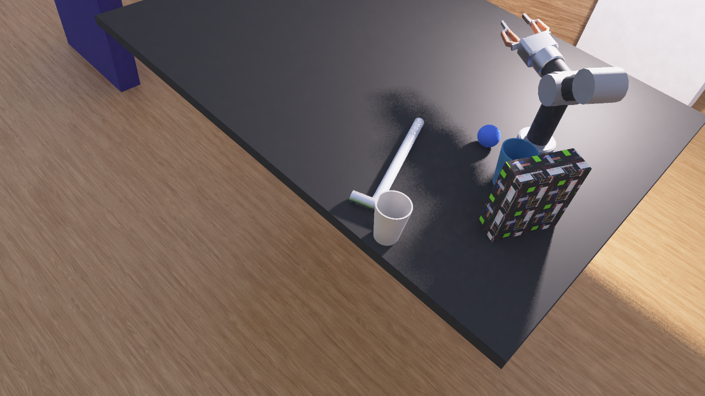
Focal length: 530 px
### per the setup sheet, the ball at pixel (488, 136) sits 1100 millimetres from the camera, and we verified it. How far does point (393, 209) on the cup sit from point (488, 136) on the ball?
309 millimetres

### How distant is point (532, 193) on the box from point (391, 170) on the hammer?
269 millimetres

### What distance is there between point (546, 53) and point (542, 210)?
341 millimetres

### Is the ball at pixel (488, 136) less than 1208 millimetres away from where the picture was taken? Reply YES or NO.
YES

